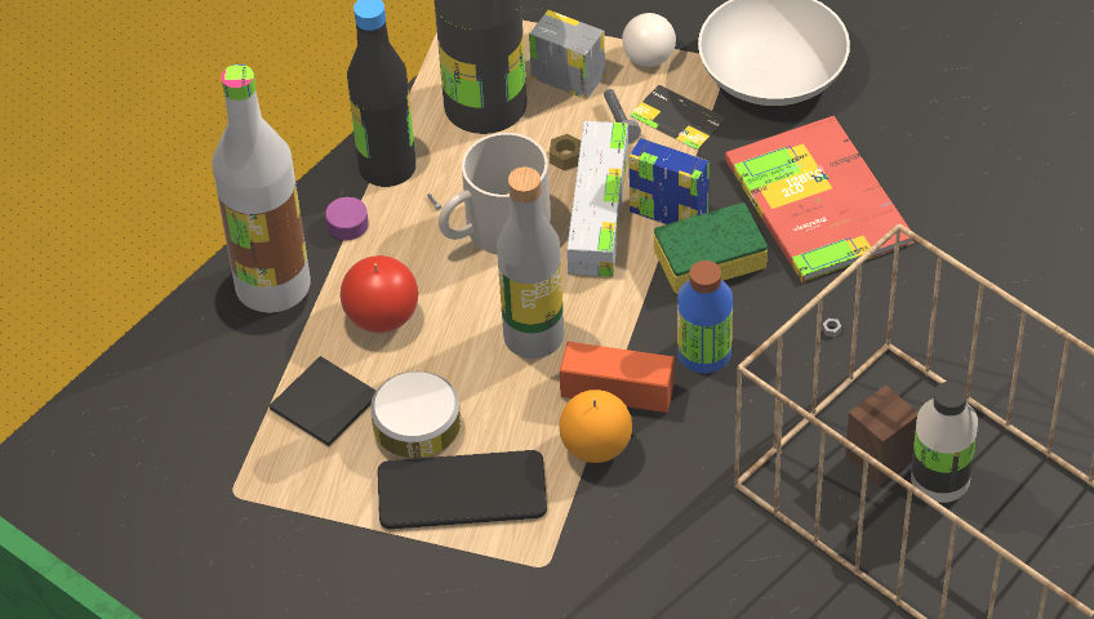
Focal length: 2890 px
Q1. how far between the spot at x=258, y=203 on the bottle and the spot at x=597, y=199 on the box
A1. 0.36 metres

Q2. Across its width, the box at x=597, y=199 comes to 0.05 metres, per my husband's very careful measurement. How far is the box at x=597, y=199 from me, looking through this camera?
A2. 3.1 metres

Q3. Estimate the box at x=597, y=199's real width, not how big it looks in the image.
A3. 0.05 metres

